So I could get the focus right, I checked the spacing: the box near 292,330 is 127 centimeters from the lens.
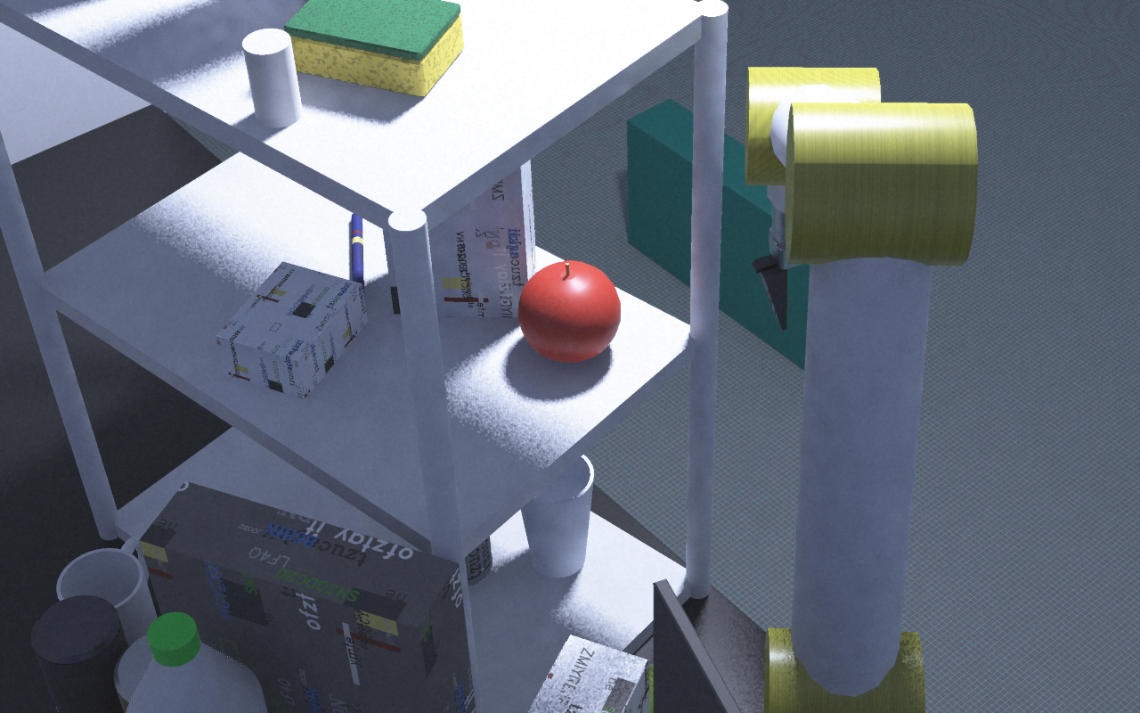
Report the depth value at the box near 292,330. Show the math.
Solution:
Depth = 127.0 cm (given)
Answer: 127.0 cm
